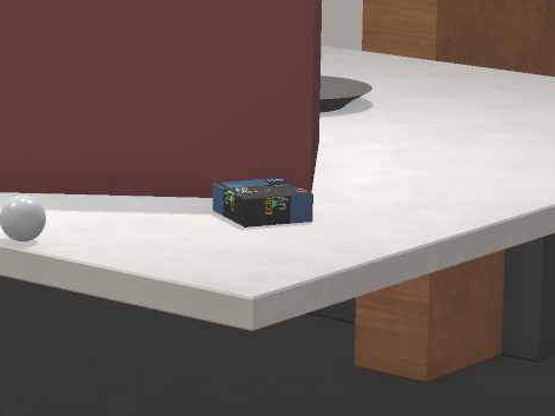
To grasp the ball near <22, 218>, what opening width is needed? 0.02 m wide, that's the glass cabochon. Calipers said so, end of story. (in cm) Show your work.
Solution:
Distance ≈ 247.4 cm
Opposite edges: (0, 218), (45, 218)
Apparent span = 45 − 0 = 45 px
Focal length ≈ 2690 px
Real span = distance × apparent span / focal length = 247.4 × 45 / 2690 = 4.1 cm
